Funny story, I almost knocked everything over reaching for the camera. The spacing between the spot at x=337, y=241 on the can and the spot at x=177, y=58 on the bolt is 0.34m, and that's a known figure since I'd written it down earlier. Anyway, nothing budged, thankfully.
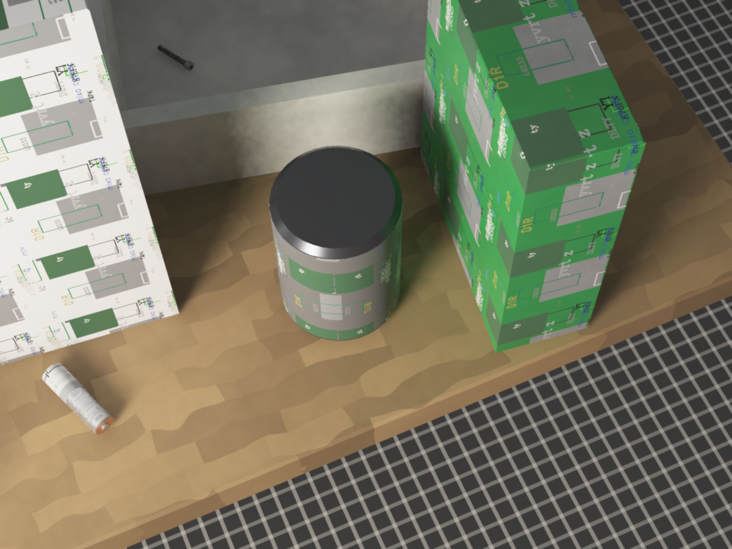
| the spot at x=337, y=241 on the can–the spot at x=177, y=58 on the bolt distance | 0.34m. |
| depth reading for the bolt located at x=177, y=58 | 1.178m. |
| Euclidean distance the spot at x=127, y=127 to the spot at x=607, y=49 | 0.45m. |
